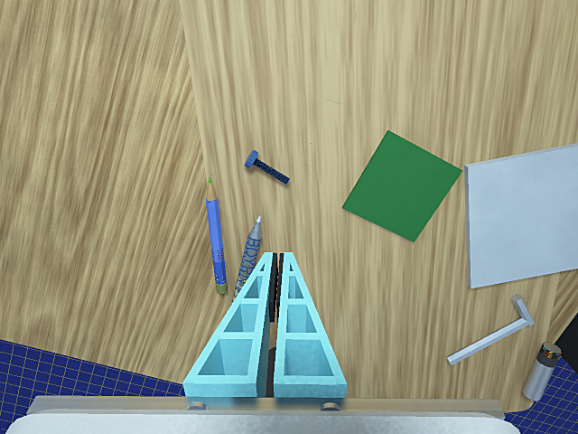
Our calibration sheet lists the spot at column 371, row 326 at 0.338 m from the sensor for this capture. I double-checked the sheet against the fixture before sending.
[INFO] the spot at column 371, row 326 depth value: 0.338 m
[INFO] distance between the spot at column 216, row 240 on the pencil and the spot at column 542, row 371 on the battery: 0.283 m
